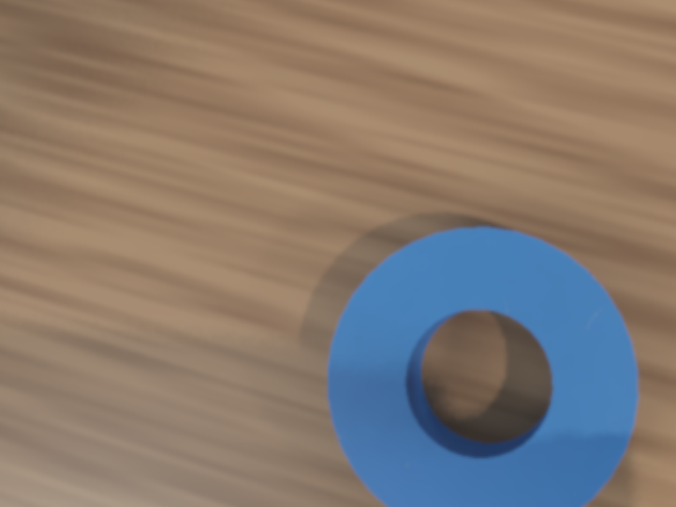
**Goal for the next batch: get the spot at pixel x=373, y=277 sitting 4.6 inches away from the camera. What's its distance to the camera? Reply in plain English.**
It's 8.5 inches away.

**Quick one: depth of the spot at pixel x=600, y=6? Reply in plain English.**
8.7 inches from the camera.

